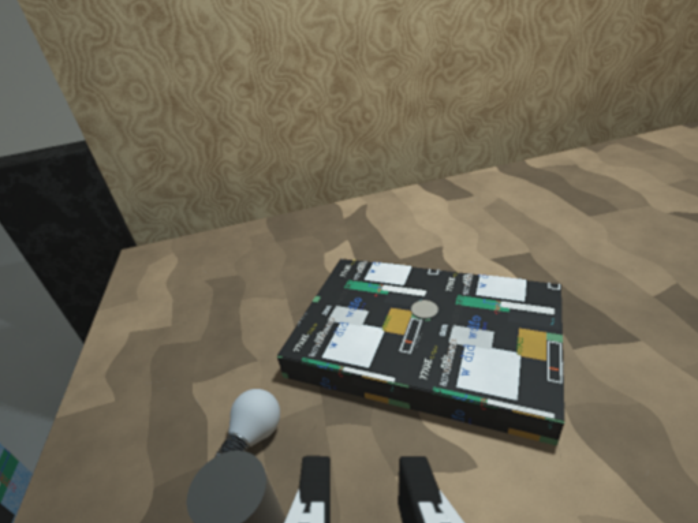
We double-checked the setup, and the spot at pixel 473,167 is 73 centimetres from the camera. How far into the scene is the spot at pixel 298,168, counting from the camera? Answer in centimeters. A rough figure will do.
65
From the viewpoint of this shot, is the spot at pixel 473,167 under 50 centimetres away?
no
